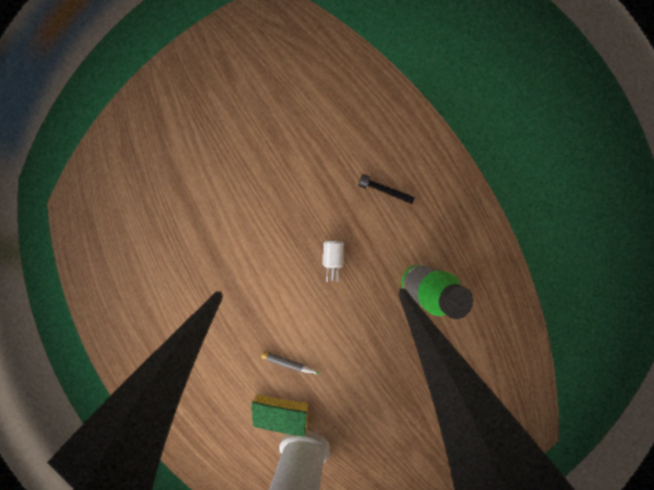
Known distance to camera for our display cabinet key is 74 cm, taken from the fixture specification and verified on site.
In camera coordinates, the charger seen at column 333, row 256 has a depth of 29.4 cm.
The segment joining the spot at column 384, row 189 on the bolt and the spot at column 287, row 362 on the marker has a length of 27.9 cm.
